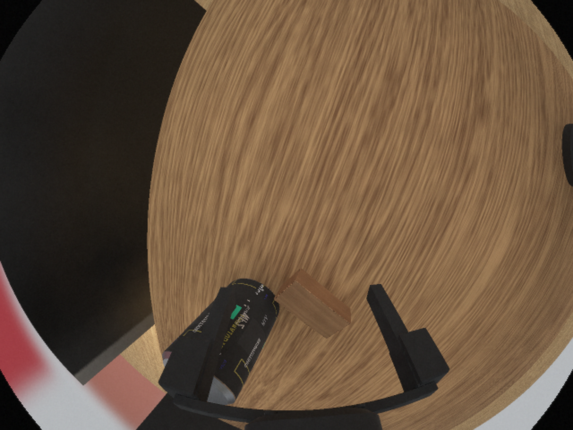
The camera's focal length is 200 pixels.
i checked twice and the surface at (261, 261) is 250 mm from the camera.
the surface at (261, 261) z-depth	250 mm.
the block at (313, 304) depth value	211 mm.
